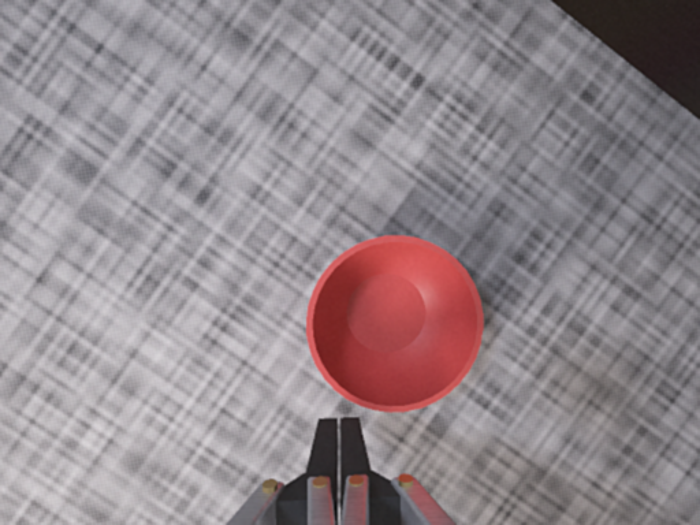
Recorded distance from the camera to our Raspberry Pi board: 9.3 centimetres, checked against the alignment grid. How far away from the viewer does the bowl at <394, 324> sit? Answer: 20.1 centimetres
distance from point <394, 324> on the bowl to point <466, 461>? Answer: 9.3 centimetres
